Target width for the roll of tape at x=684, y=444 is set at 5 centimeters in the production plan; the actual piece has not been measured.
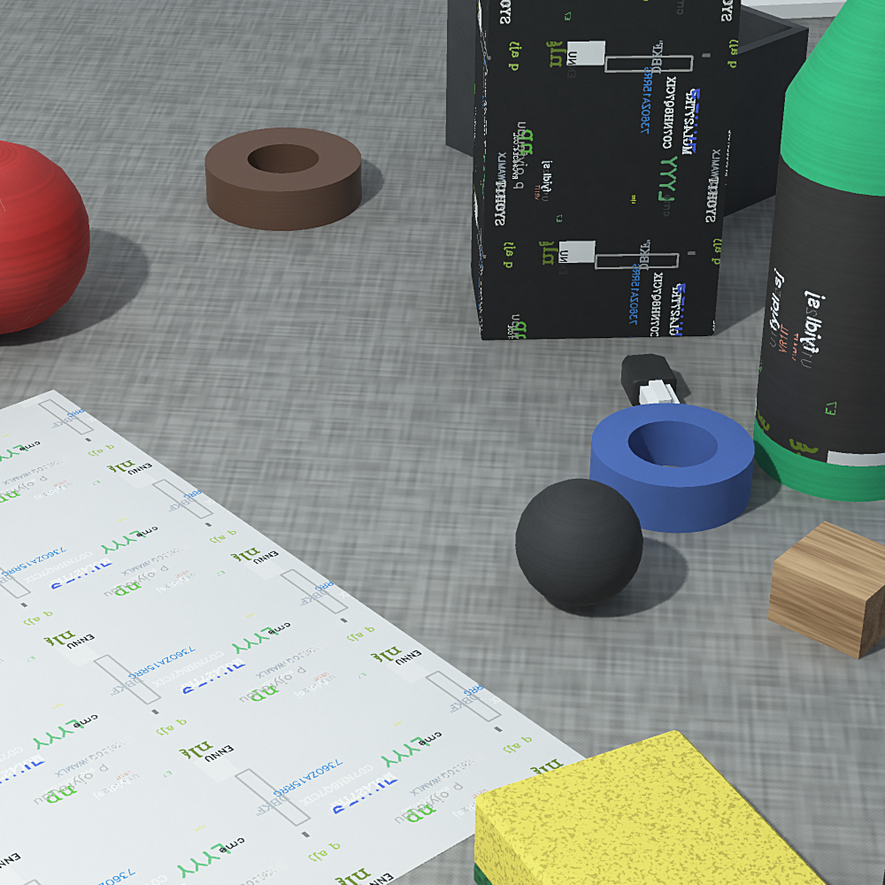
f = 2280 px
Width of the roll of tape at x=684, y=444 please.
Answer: Approx. 5.6 centimeters.
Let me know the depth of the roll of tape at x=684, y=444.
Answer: Approx. 83 centimeters.
